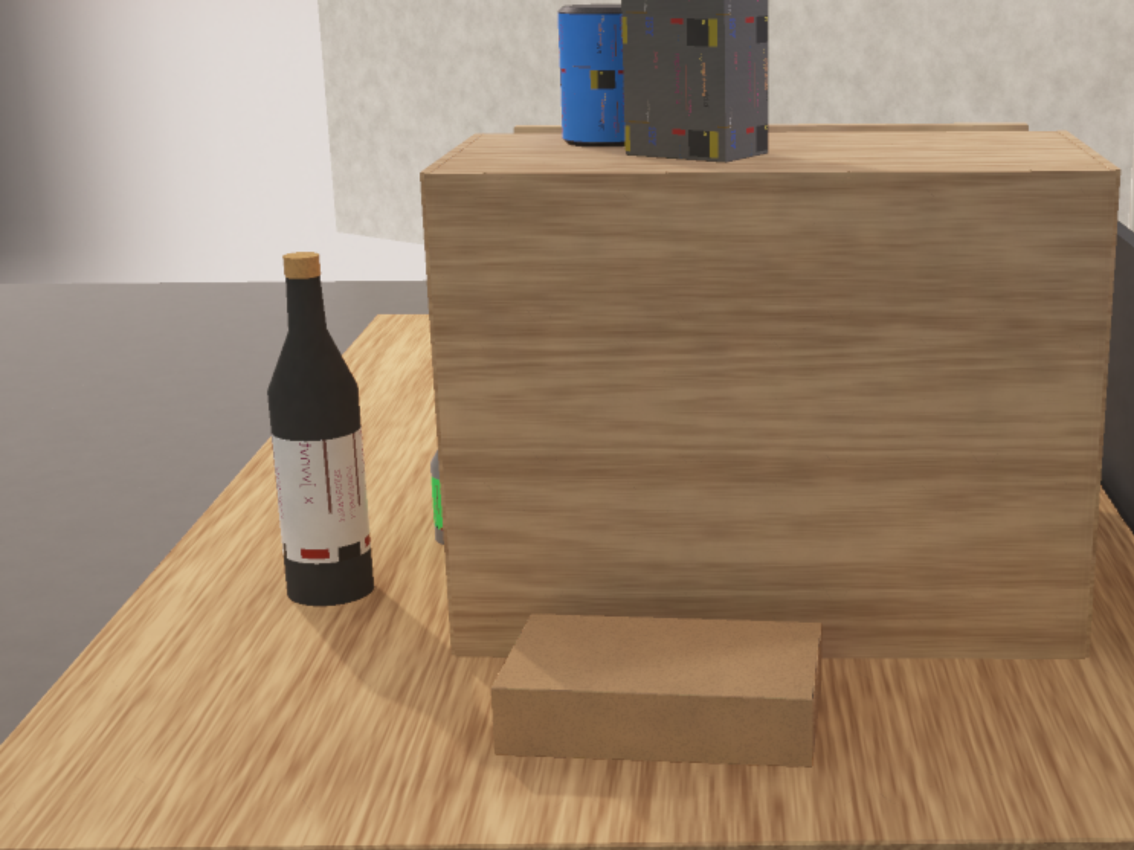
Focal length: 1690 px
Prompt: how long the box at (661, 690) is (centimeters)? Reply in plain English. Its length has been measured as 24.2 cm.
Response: 24.2 cm end to end.

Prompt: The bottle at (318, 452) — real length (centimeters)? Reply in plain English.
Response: It's 32.3 cm long.

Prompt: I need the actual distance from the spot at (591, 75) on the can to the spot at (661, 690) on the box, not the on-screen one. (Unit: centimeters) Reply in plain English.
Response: 53.9 cm

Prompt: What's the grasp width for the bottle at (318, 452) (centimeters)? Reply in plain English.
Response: 7.7 cm wide.

